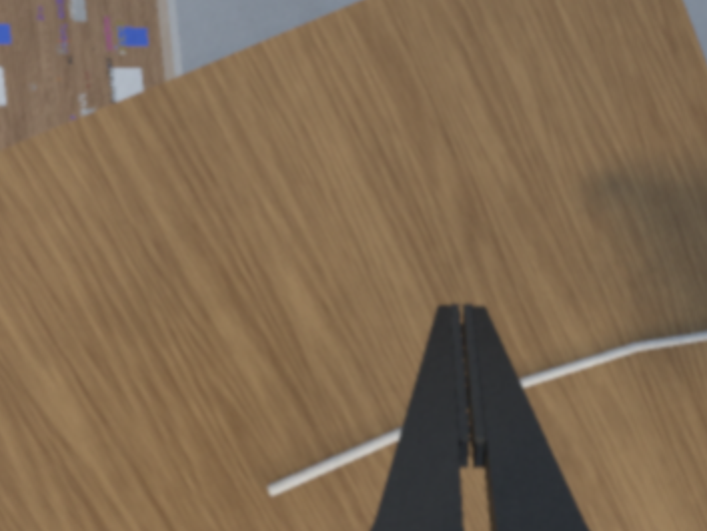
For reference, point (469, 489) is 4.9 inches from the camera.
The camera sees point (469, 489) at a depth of 4.9 inches.
